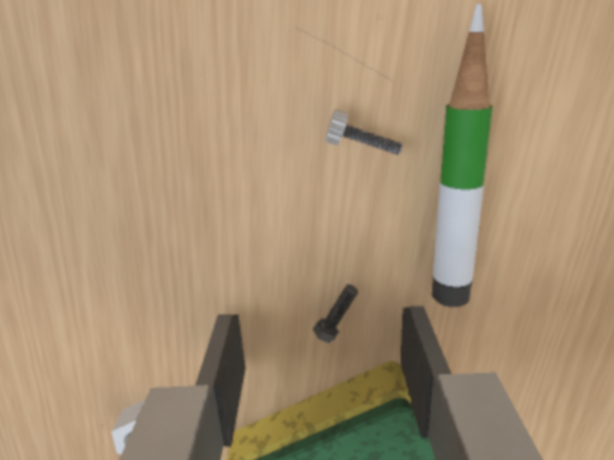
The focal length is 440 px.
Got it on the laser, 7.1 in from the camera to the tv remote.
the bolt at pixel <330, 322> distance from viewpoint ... 5.8 in.
